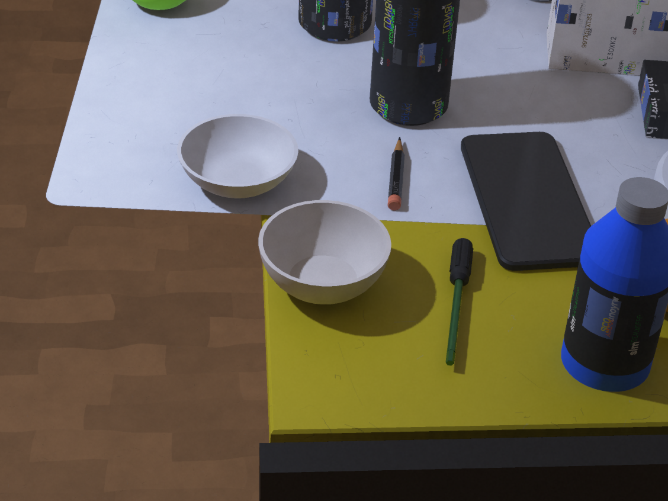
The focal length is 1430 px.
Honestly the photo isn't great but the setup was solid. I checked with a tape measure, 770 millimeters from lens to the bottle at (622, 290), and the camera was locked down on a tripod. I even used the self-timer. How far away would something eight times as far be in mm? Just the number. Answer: 6160
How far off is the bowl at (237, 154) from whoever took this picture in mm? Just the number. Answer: 969
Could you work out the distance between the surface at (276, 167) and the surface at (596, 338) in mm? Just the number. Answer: 265
